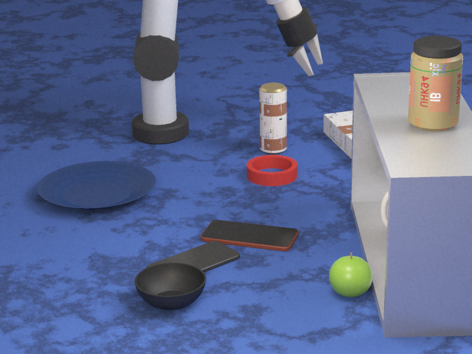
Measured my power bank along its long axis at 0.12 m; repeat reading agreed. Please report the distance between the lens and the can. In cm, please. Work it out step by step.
Physical size ~ 14.1 cm
Edges: (272, 82), (273, 154)
Apparent size = sqrt((273 - 272)**2 + (154 - 82)**2) = 72 px
Focal length ~ 1110 px
Distance = focal length * physical size / apparent size = 1110 * 14.1 / 72 = 217.4 cm
